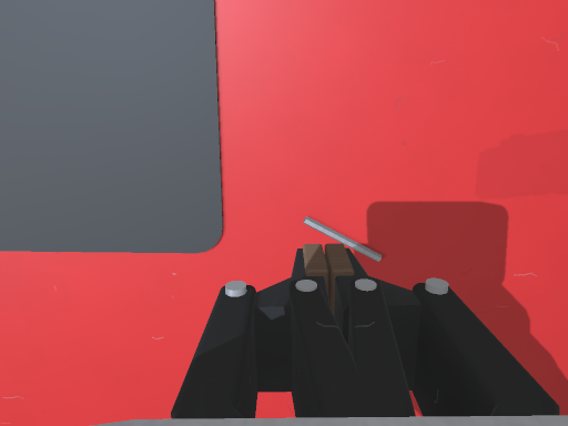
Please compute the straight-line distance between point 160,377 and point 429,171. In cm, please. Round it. ~20 cm
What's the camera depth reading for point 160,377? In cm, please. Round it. ~24 cm
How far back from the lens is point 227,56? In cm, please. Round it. ~18 cm
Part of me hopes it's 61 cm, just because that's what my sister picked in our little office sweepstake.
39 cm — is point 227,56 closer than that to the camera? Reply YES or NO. YES
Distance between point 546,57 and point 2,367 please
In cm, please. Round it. ~34 cm
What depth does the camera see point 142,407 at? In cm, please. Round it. ~24 cm
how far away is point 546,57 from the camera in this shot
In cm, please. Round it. ~18 cm
